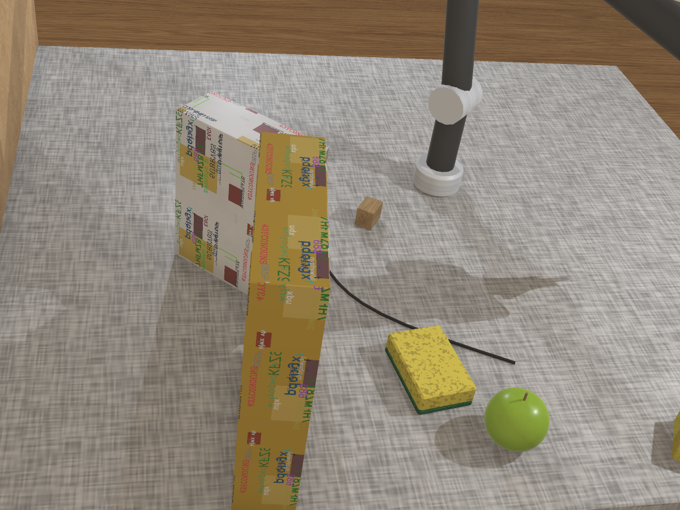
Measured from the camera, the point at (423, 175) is 1200 millimeters away.
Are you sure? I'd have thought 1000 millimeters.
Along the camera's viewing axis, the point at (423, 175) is 1200 millimeters out.
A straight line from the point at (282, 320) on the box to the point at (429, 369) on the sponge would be 323 millimeters long.
